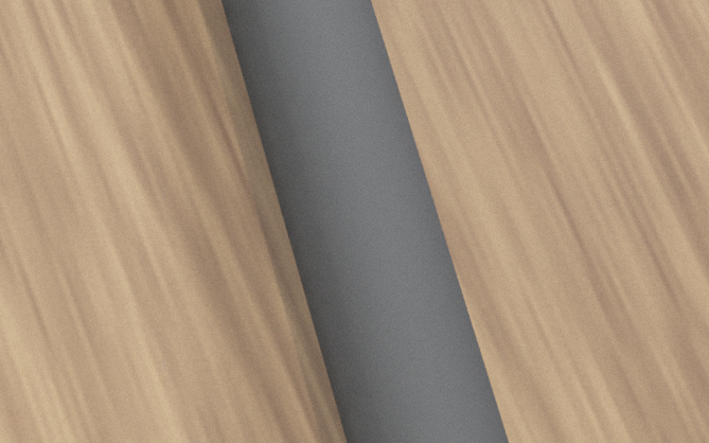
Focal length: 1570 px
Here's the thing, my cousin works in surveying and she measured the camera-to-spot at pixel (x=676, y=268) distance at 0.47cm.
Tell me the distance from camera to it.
I think there's been a mix-up: it looks like 27.6cm, not 0.47cm.
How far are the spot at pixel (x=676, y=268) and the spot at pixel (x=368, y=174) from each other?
~6.2cm
